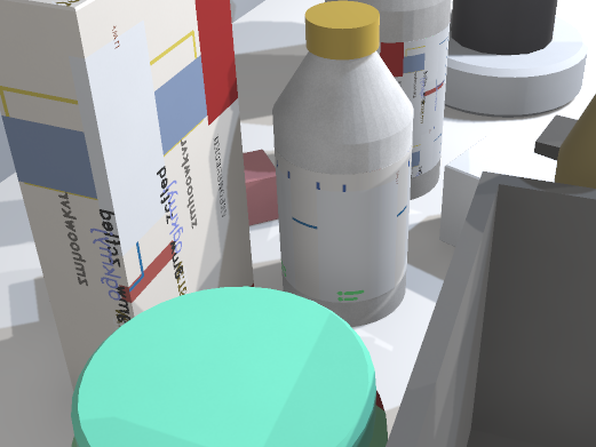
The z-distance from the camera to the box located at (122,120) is 278 mm.
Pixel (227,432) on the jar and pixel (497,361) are 140 mm apart.
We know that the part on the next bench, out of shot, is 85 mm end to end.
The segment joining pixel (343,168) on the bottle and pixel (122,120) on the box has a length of 105 mm.
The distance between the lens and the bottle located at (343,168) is 352 mm.
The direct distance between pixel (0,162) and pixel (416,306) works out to 444 mm.
